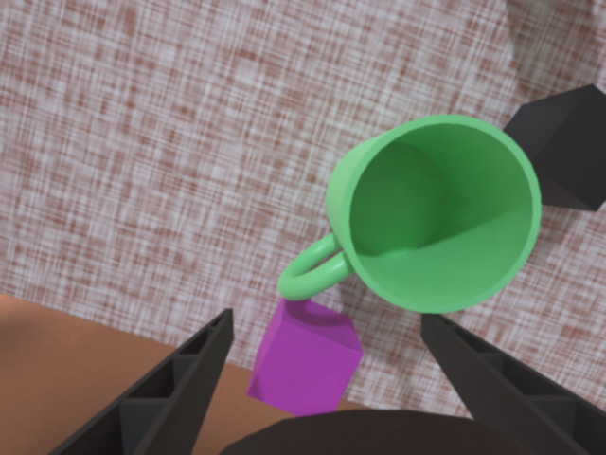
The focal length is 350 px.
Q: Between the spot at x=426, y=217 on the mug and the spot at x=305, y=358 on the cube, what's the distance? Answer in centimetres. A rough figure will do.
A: Roughly 11 cm in a straight line.
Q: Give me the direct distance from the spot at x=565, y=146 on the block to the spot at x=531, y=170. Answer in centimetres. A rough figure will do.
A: Roughly 5 cm.
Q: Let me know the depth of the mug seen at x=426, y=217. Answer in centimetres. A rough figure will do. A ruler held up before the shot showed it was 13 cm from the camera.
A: Depth: 13 cm.
